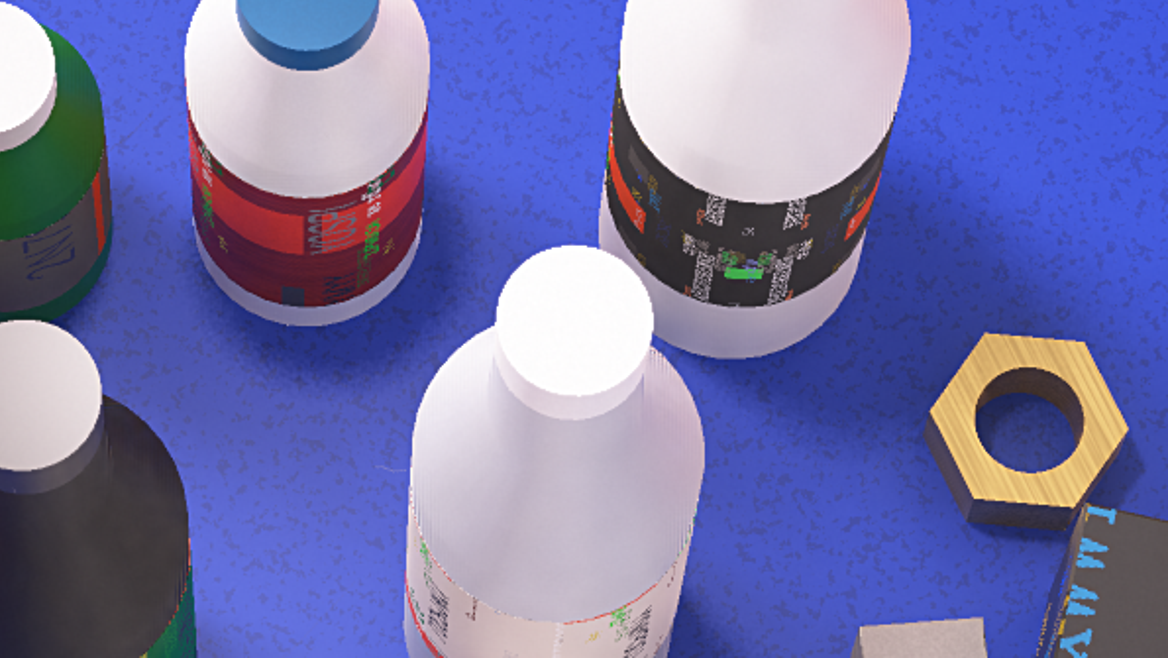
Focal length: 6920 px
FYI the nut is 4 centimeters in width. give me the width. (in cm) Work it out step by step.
True span = 4.0 cm, as given
There's nothing to calculate: the width is 4.0 cm.
